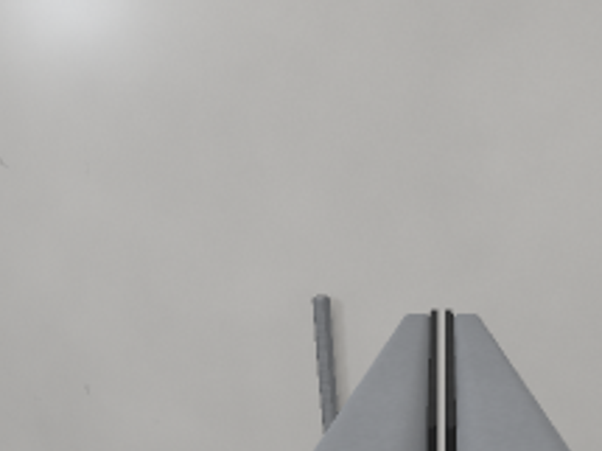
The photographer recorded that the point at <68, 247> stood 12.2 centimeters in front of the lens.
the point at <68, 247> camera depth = 12.2 centimeters
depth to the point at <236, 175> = 10.9 centimeters
